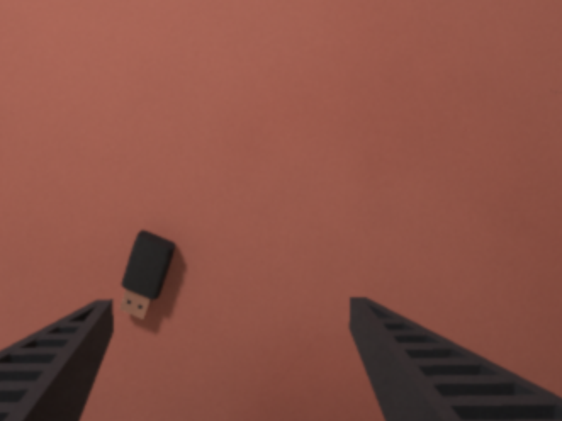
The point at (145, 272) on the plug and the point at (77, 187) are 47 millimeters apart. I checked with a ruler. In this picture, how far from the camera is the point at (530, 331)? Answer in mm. about 231 millimeters
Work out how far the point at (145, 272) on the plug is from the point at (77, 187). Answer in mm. 47 millimeters
